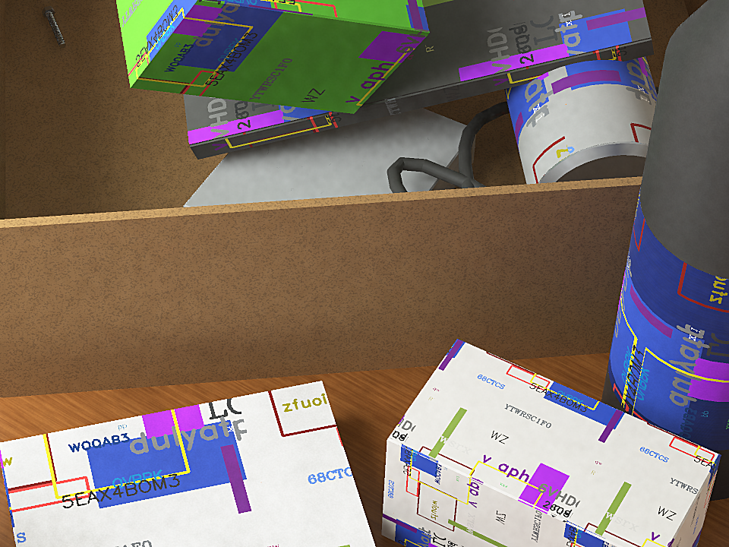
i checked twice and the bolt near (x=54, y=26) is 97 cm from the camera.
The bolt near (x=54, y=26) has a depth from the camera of 97 cm.
